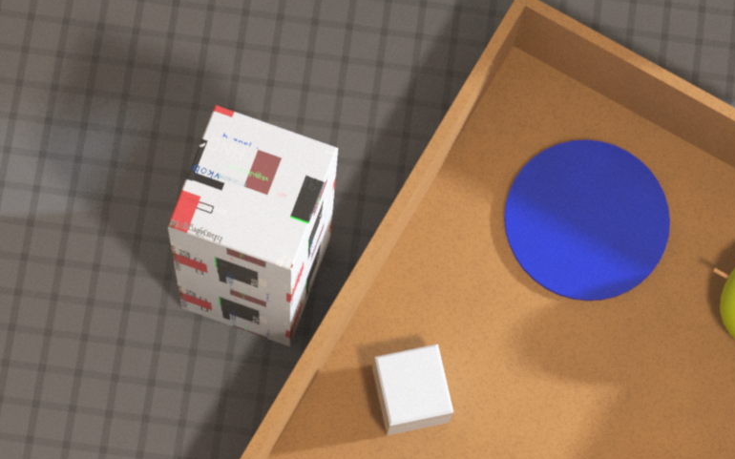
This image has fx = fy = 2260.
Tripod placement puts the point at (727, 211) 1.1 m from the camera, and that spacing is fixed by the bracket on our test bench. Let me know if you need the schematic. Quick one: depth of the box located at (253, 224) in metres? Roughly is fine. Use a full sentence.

The camera is separated from the box located at (253, 224) by 0.9 m.

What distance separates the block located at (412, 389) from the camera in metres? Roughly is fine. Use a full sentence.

The block located at (412, 389) sits 1 m from the camera.

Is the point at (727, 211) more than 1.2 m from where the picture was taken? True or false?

false

